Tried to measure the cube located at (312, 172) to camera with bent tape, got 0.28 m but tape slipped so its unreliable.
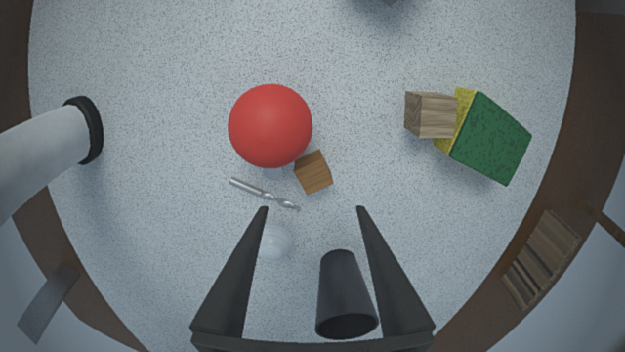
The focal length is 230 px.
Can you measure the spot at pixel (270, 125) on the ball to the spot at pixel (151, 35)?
Approx. 0.17 m
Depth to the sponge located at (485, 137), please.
Approx. 0.18 m
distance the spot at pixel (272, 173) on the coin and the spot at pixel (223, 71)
Approx. 0.11 m
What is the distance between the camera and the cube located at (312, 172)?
Approx. 0.2 m
